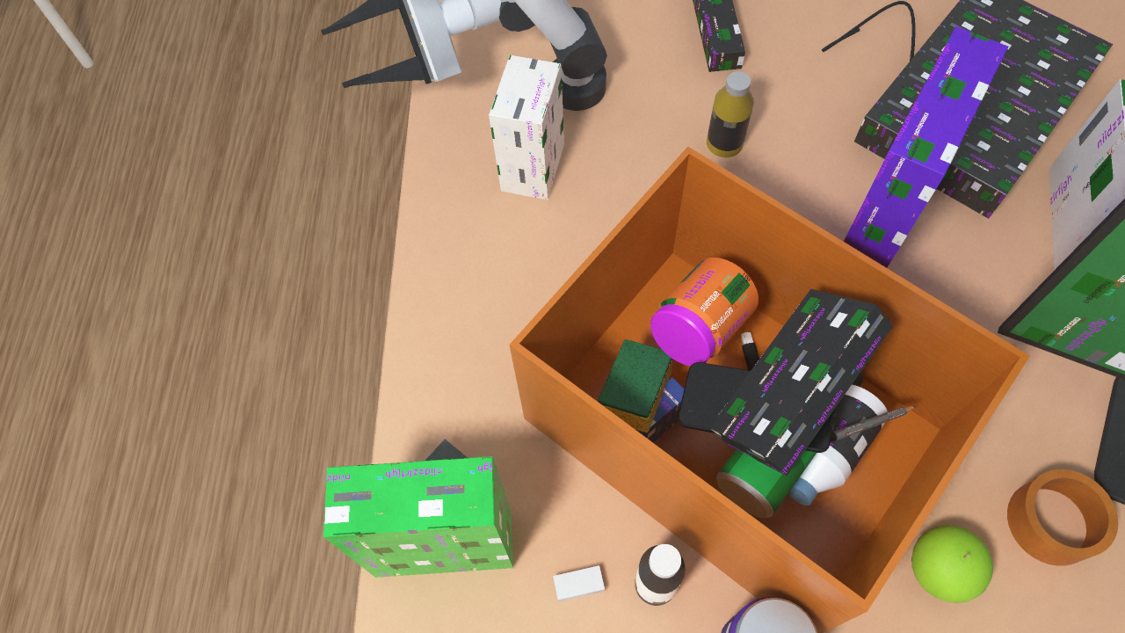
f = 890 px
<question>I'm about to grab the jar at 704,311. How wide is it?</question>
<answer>about 79 millimeters</answer>
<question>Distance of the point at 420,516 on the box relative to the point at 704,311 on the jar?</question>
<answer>about 356 millimeters</answer>
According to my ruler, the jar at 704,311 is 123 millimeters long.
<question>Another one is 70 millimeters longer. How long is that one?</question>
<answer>193 millimeters</answer>
